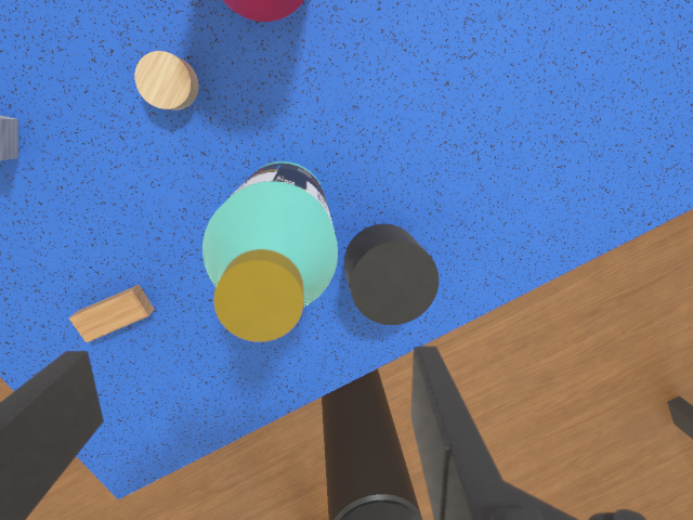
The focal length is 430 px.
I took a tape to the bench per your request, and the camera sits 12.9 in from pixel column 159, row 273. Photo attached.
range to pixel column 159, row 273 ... 12.9 in.
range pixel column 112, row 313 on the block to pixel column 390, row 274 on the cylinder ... 8.2 in.
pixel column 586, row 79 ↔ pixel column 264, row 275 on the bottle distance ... 11.8 in.
